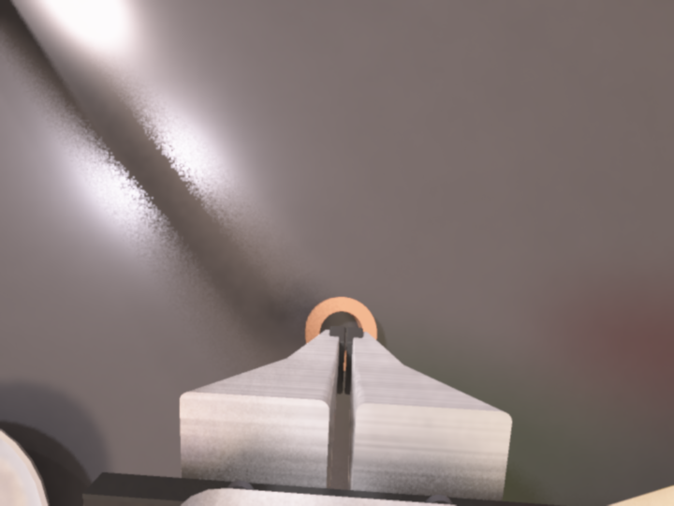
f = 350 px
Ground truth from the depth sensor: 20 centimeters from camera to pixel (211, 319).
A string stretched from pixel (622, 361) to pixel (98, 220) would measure 33 centimeters.
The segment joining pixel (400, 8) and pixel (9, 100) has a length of 25 centimeters.
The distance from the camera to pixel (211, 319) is 20 centimeters.
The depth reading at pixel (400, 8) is 24 centimeters.
